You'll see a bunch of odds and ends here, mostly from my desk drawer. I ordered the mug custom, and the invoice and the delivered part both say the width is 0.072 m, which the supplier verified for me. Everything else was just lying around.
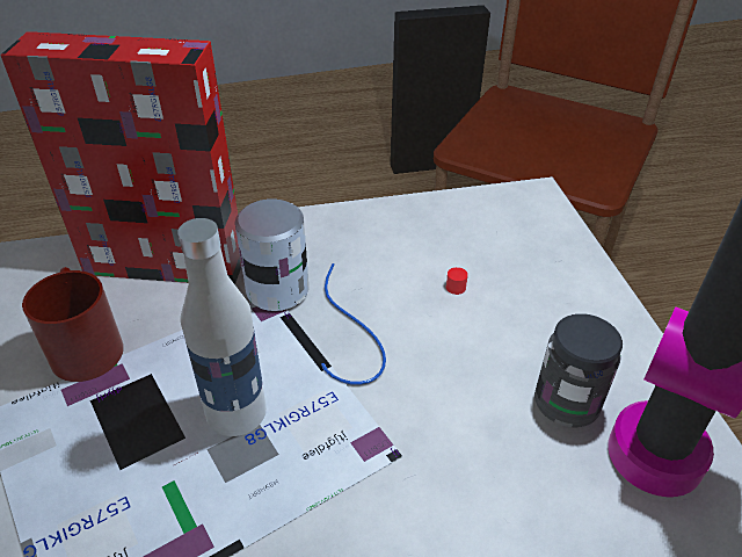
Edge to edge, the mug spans 0.072 m.
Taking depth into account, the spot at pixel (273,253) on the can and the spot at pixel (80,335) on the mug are 0.201 m apart.
